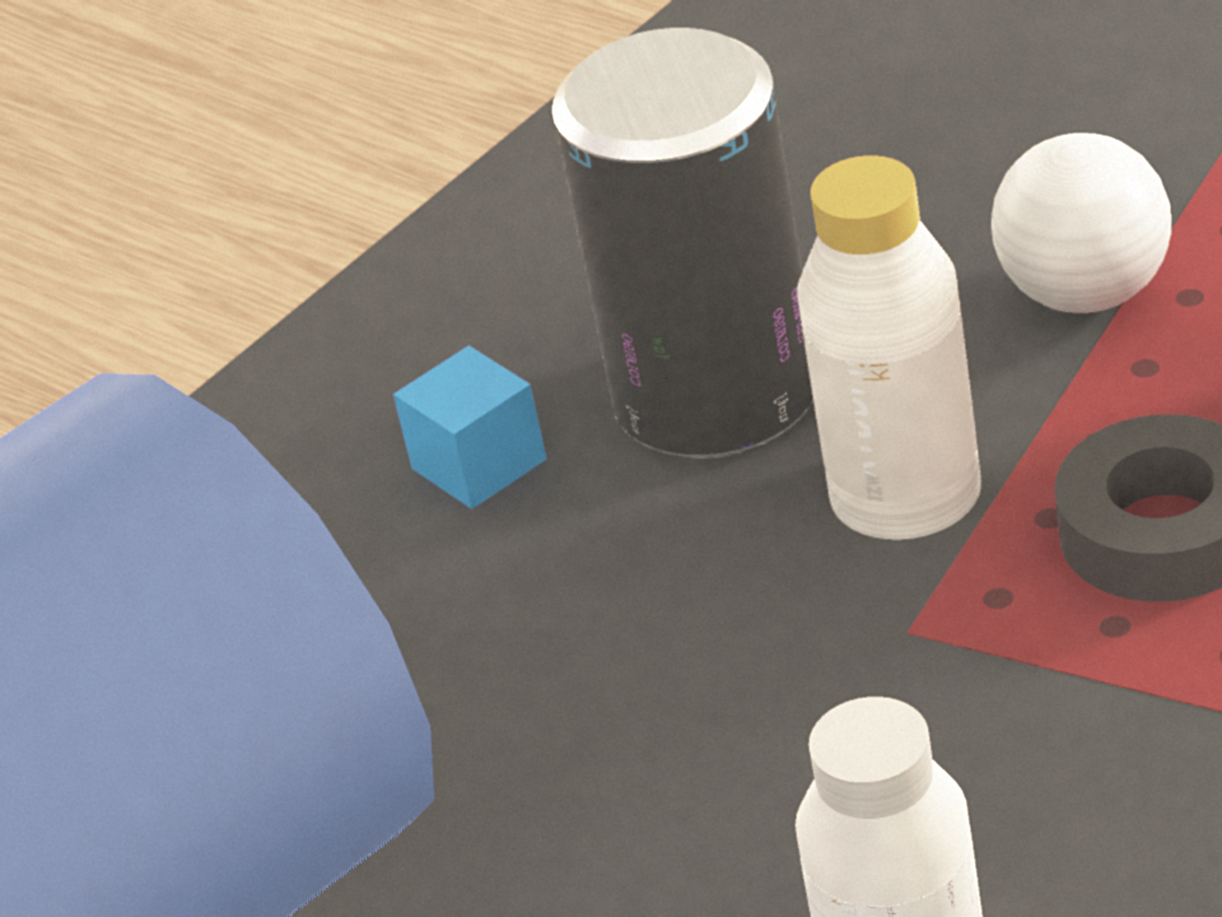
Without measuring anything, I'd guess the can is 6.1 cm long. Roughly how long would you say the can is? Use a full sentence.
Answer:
The overall length of the can works out to 13.3 cm.
